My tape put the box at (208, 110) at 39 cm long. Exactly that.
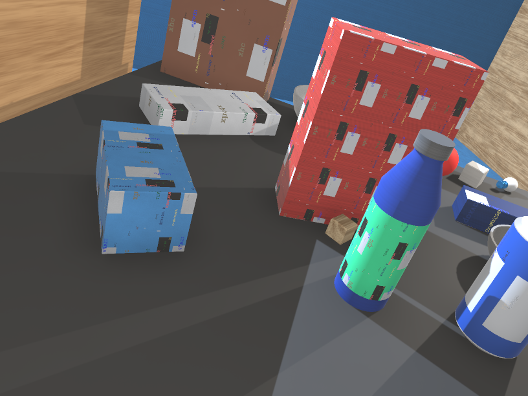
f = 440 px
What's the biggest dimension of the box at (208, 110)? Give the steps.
True size = 39.0 cm (your figure)
Answer: 39.0 cm
